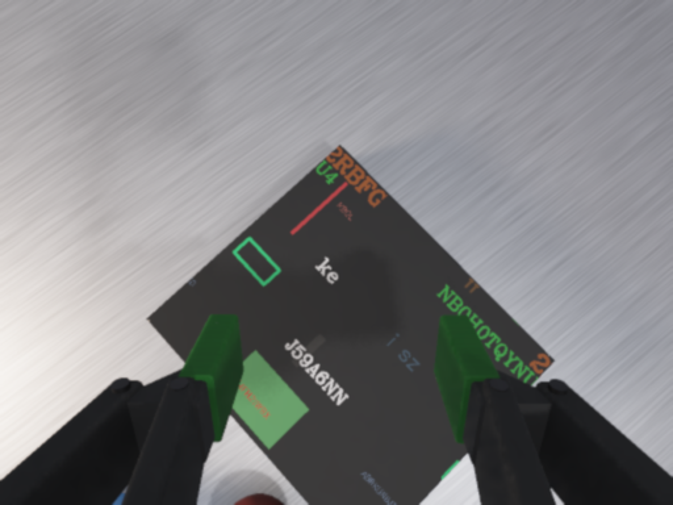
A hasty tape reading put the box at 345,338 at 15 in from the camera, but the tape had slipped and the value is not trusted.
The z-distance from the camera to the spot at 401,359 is 9 in.
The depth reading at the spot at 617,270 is 10 in.
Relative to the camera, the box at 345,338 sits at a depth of 9 in.
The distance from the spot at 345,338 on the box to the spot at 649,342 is 7 in.
